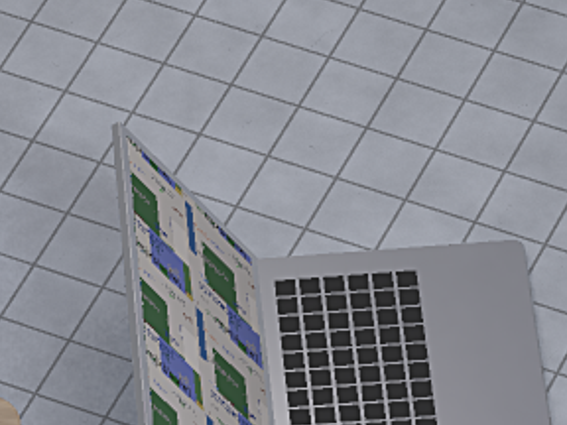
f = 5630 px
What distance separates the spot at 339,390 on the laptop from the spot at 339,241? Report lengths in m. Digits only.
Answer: 0.17
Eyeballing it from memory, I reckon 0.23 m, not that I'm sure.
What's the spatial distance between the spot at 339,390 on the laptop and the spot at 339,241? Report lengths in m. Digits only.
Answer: 0.17
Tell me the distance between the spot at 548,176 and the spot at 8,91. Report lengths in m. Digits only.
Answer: 0.44
